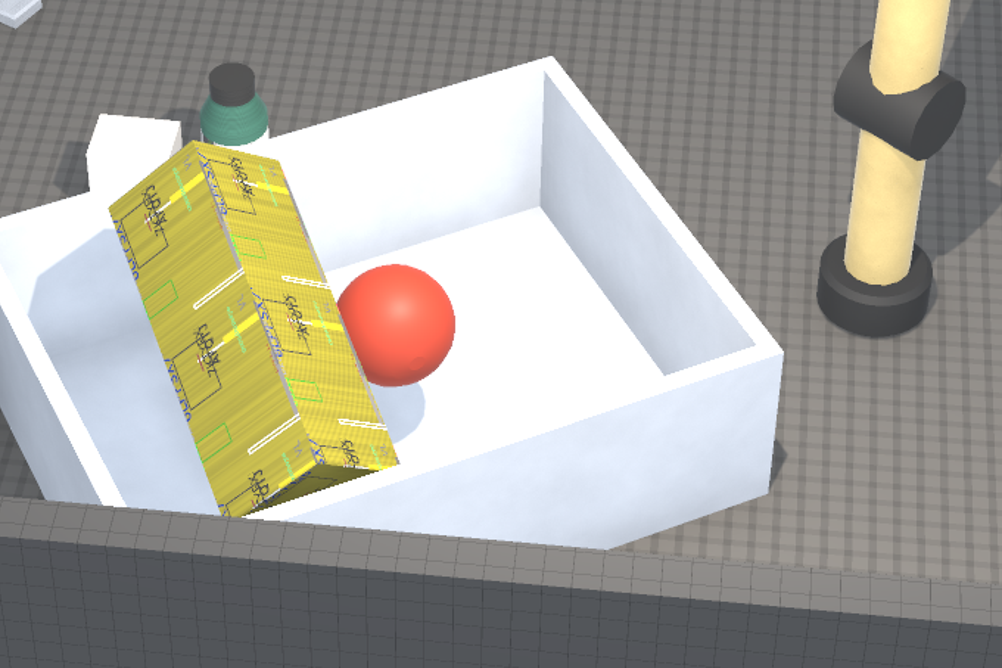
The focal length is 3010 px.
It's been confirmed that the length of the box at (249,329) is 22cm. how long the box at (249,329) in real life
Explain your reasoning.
True size ~ 22.0 cm (as stated)
No estimate is needed, so the answer is 22.0 cm.
